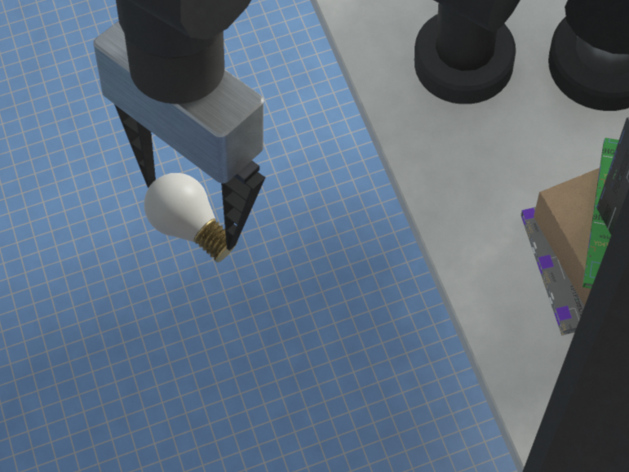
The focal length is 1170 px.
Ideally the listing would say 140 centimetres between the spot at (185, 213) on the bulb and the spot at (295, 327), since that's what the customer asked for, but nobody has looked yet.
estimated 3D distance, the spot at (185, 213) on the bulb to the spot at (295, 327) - 122 centimetres
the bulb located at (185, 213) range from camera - 94 centimetres
